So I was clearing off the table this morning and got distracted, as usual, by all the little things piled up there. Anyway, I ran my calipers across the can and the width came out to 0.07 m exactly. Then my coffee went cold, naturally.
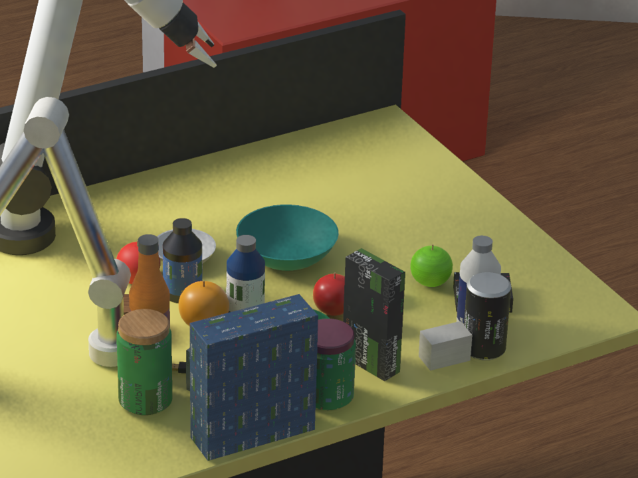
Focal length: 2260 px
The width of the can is 0.07 m.
